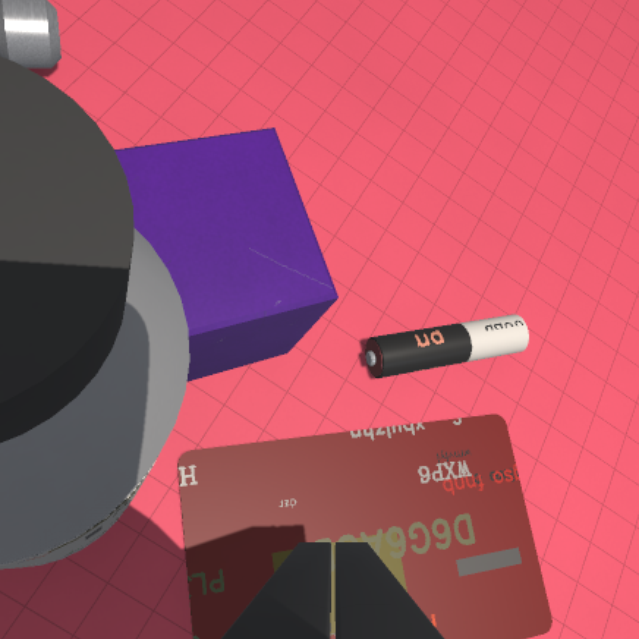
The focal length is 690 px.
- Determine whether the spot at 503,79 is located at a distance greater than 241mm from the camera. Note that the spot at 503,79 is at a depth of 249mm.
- Yep.
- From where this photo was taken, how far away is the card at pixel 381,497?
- 184mm.
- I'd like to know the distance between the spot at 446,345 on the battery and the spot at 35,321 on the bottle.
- 150mm.
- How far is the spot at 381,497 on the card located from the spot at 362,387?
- 30mm.
